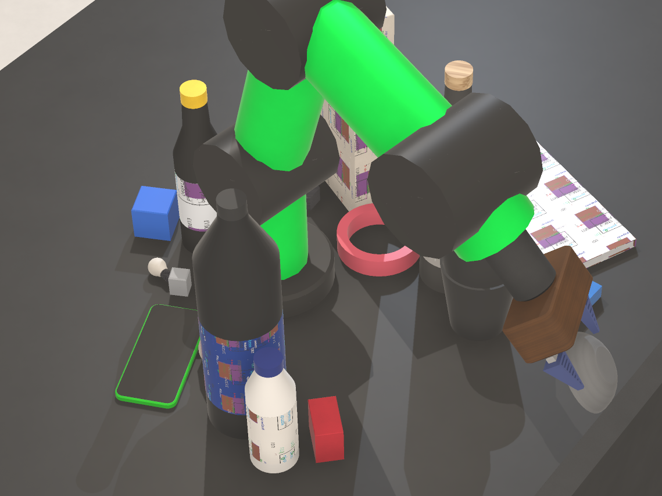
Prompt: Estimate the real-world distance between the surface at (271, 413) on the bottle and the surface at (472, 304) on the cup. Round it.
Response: 1 foot.

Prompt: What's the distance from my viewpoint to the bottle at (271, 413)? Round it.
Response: 6 feet.

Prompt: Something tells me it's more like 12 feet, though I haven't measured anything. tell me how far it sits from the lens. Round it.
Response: 6 feet.

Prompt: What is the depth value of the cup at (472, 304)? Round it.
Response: 7 feet.

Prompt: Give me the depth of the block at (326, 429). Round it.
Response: 6 feet.

